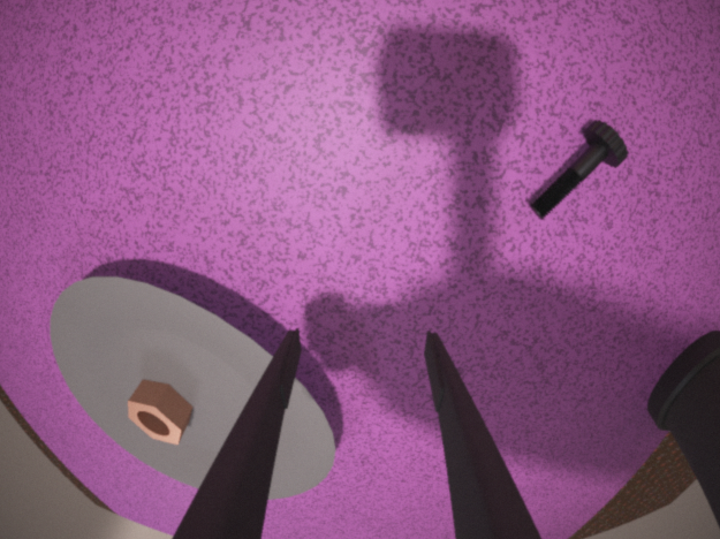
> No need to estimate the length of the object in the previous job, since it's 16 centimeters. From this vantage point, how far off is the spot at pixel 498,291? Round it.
14 centimeters
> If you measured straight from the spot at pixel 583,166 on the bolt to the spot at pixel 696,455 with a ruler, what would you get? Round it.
21 centimeters
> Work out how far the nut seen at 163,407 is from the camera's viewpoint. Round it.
17 centimeters
